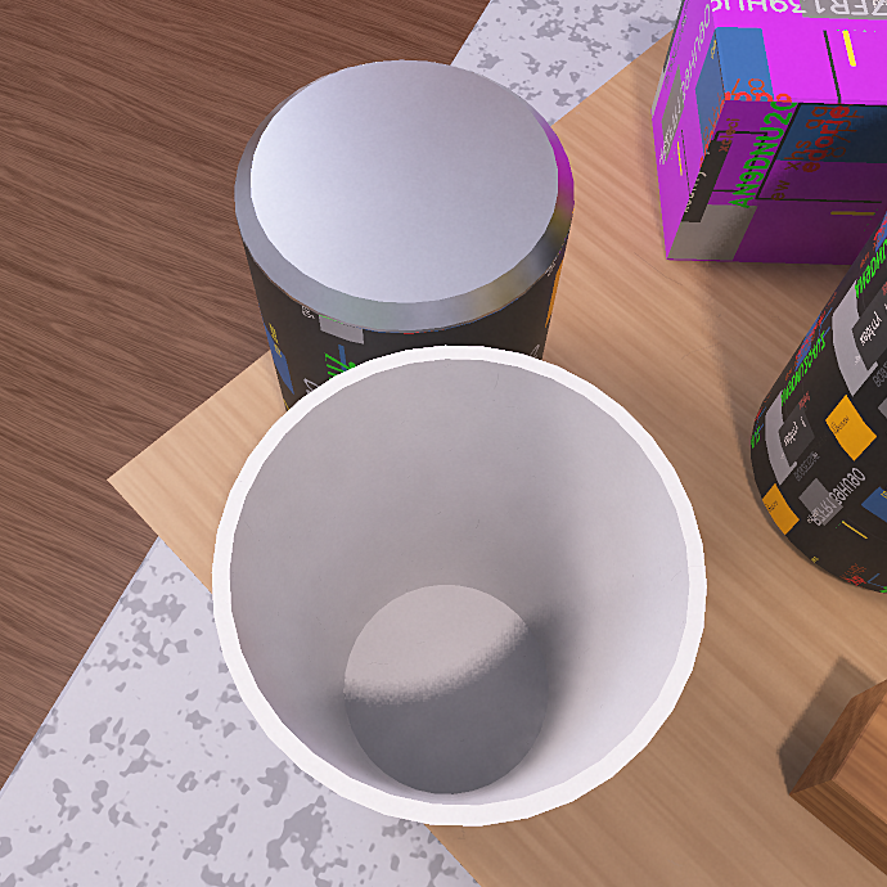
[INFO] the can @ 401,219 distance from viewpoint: 0.21 metres
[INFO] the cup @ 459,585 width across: 0.09 metres
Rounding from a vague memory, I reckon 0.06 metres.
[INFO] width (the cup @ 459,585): 0.09 metres
